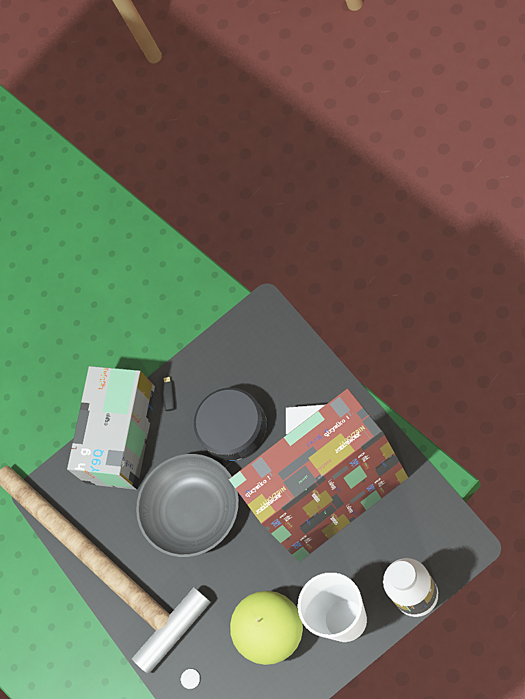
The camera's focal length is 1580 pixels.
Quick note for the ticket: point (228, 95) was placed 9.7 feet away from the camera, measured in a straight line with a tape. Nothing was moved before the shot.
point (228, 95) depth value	9.7 feet
